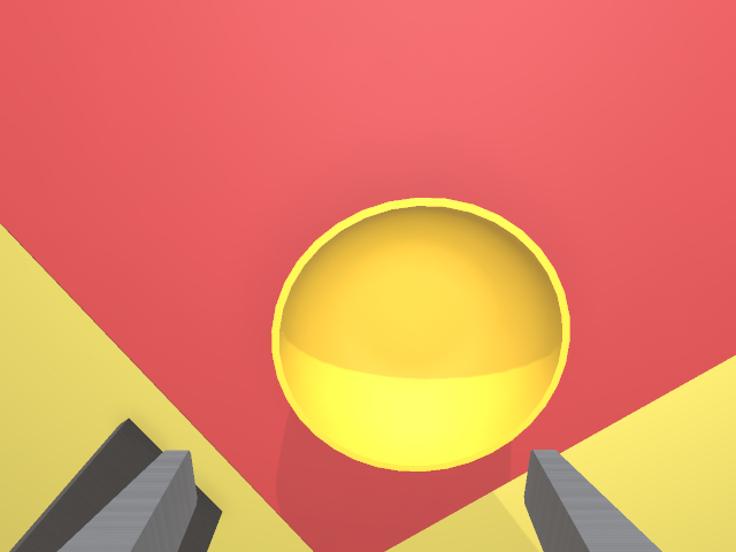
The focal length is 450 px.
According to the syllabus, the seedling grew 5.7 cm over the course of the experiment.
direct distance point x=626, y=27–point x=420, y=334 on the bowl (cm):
15
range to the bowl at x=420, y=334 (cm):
22
